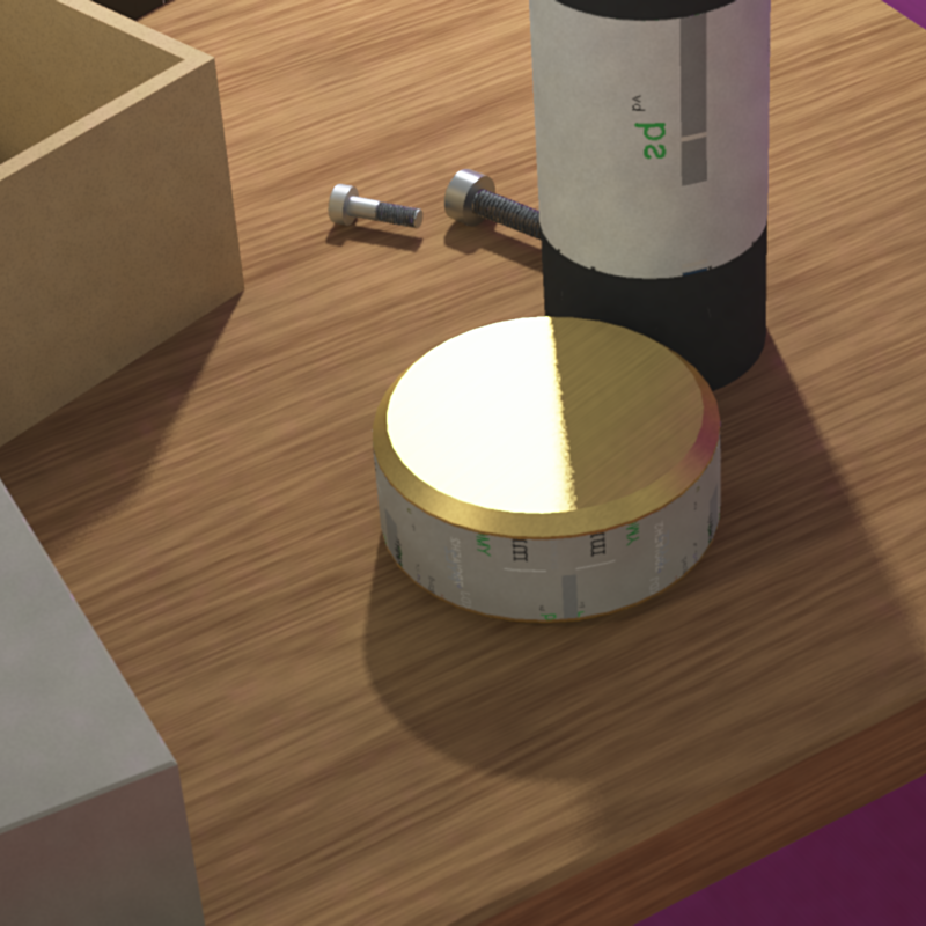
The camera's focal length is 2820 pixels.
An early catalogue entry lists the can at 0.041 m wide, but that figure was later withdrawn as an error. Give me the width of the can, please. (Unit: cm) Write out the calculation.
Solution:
Distance ≈ 67.8 cm
Opposite edges: (375, 470), (720, 470)
Span in the image = 720 - 375 = 345 px
Actual span = distance * span in the image / focal length = 67.8 * 345 / 2820 = 8.3 cm
